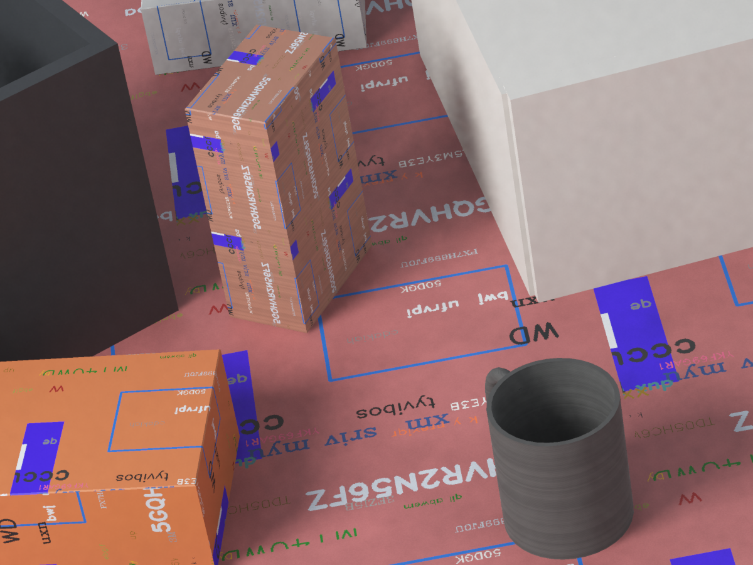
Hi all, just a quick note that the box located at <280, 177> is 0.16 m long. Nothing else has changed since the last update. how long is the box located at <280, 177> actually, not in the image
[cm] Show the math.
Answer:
Physical size ≈ 16.0 cm, as given
No estimate is needed, so the answer is 16.0 cm.
